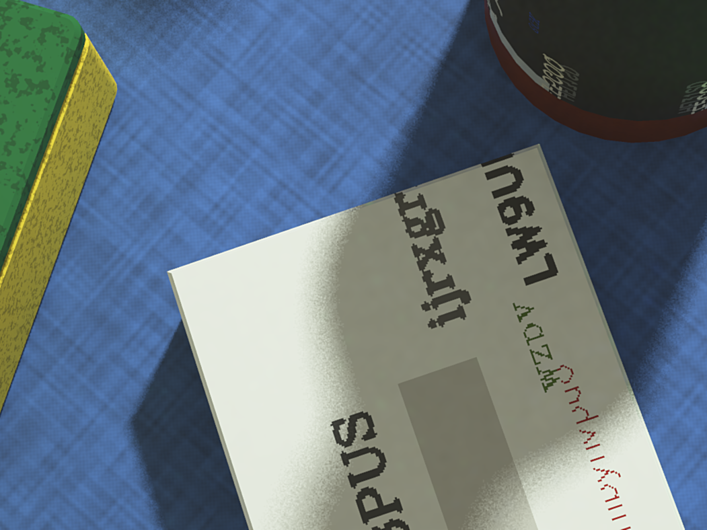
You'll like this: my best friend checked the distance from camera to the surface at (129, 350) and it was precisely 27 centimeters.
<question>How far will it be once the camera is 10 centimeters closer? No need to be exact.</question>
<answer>Going by the figure you gave, it's 17 centimeters.</answer>
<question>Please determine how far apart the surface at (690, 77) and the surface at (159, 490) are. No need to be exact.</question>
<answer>I get 10 centimeters.</answer>
